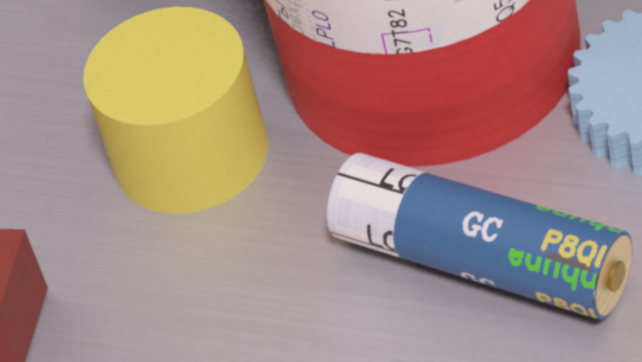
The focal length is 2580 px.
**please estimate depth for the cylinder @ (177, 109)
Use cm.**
About 61.5 centimetres.

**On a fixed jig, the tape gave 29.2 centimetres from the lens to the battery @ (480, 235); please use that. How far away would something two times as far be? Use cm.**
Going by the figure you gave, it's 58.4 centimetres.

